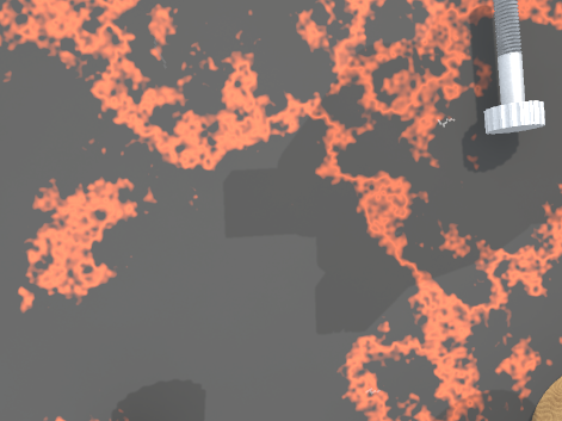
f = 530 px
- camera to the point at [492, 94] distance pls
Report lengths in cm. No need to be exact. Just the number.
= 19
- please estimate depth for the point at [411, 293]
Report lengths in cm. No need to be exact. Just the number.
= 19
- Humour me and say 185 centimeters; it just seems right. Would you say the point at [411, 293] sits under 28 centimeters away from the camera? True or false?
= True
